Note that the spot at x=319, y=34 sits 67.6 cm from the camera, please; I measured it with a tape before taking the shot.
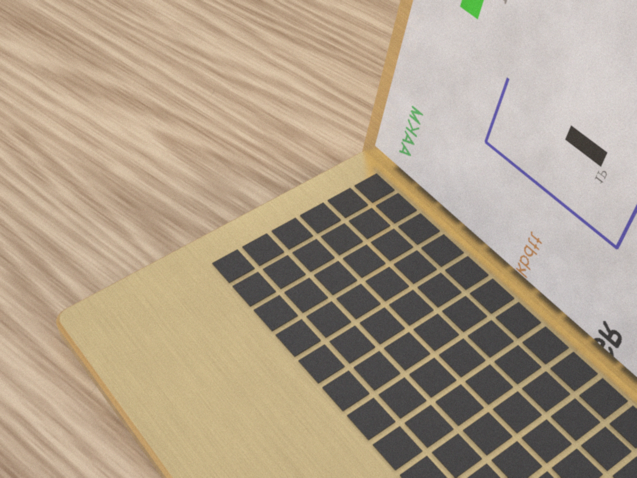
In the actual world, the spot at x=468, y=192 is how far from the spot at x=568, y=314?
It comes to 8.1 cm.
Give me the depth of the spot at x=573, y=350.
Depth: 49.6 cm.
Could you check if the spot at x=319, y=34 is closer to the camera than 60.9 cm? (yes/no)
no
